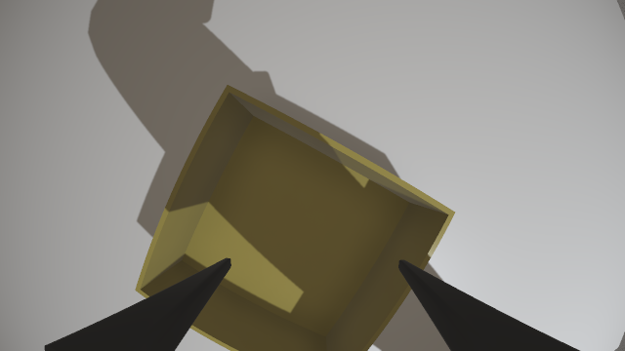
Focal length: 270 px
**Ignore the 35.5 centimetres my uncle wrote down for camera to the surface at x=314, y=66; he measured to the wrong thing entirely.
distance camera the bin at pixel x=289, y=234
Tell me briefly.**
It's roughly 27.2 centimetres from the lens.

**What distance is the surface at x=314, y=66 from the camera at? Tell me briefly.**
About 27.2 centimetres from the camera.

